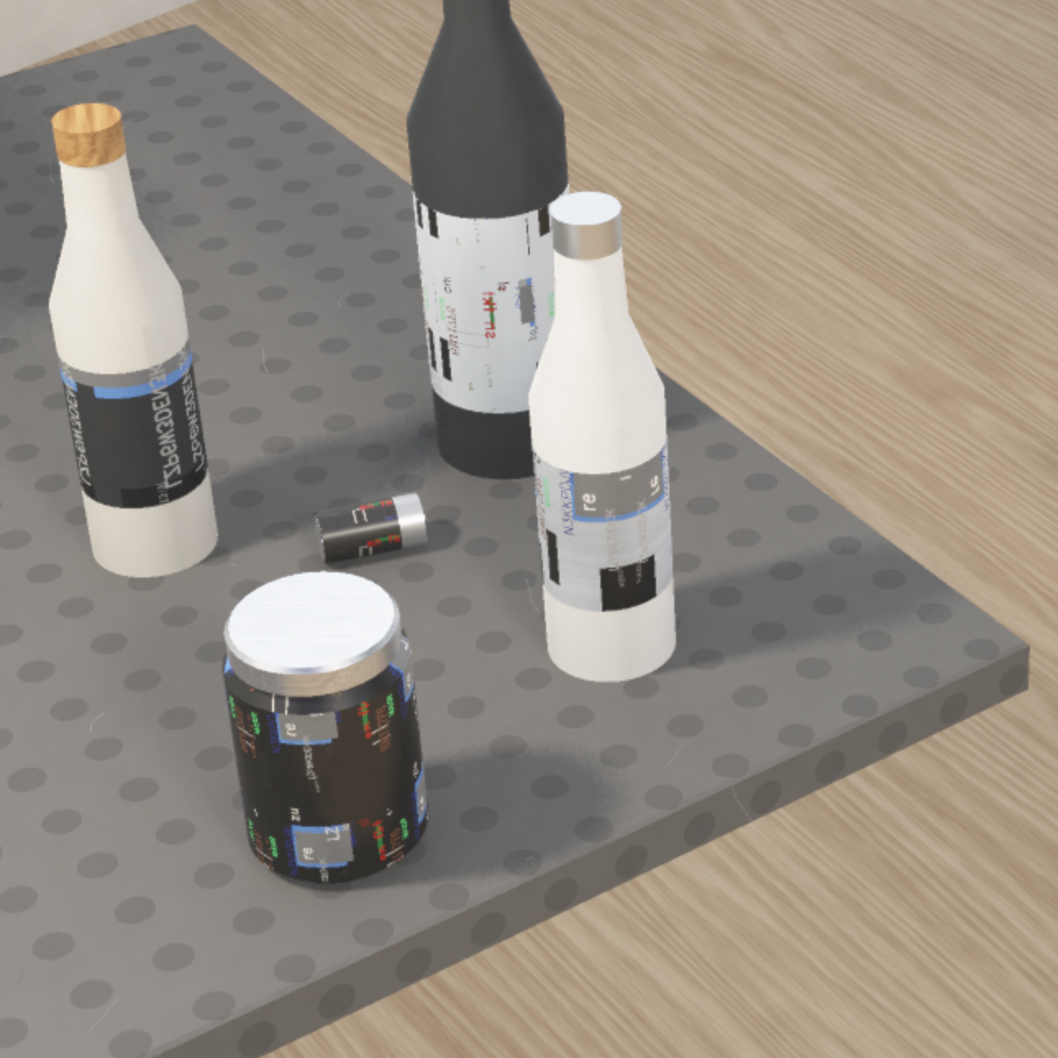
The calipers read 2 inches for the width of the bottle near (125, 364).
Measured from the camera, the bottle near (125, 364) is 47 inches away.
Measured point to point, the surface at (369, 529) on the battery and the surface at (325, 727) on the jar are 9 inches apart.
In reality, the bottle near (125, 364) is 2 inches wide.
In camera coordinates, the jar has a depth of 41 inches.
